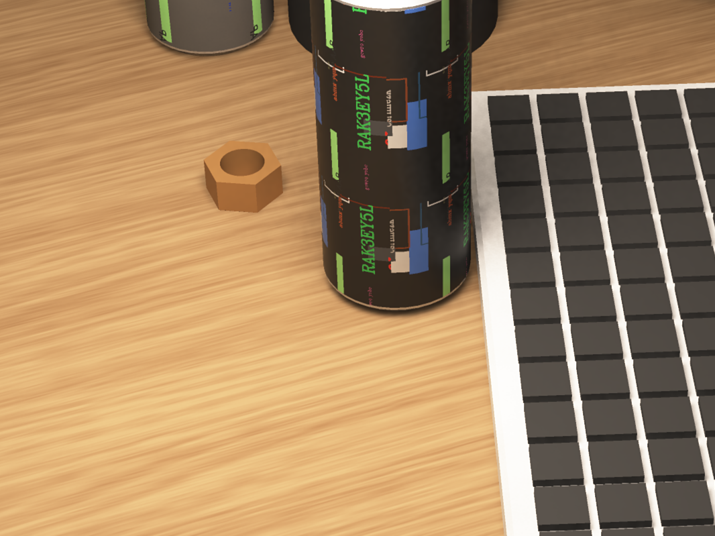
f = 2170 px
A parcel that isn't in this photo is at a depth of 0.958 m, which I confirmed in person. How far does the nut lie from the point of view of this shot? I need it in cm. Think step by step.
True span ≈ 2.8 cm
Edges: (205, 176), (281, 176)
Span in the image = 281 − 205 = 76 px
Distance = focal length × true span / span in the image = 2170 × 2.8 / 76 = 79.9 cm
